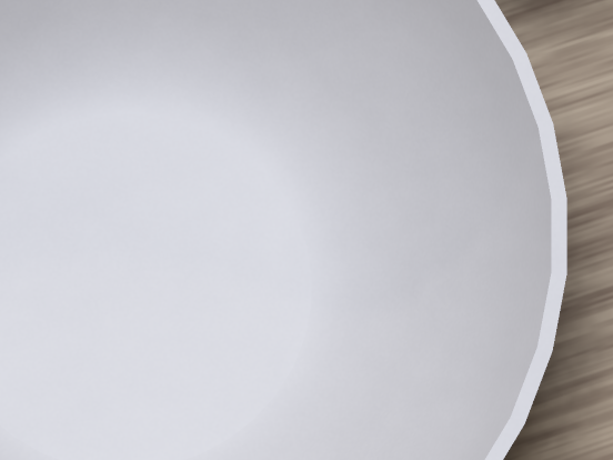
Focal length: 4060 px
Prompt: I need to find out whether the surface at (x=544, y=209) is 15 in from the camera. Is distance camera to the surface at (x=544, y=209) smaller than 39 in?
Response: yep

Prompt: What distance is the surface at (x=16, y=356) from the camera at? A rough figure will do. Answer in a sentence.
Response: Along the camera's viewing axis, the surface at (x=16, y=356) is 32 in out.

